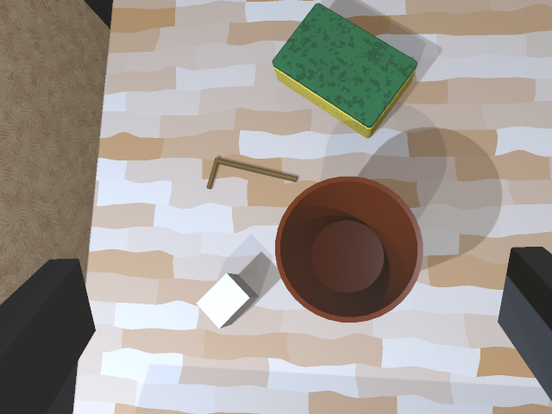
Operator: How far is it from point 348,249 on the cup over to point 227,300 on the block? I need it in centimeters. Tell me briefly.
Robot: From point 348,249 on the cup to point 227,300 on the block it is 9.4 centimeters.
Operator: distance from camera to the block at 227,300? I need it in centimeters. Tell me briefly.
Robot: Seen from the camera, the block at 227,300 lies at a depth of 31.3 centimeters.
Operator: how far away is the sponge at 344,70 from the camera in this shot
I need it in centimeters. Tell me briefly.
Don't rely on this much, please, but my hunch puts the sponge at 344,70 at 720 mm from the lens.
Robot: The z-distance from the camera to the sponge at 344,70 is 33.2 centimeters.
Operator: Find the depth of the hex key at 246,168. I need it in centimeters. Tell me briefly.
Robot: The distance from the camera to the hex key at 246,168 is 35.9 centimeters.
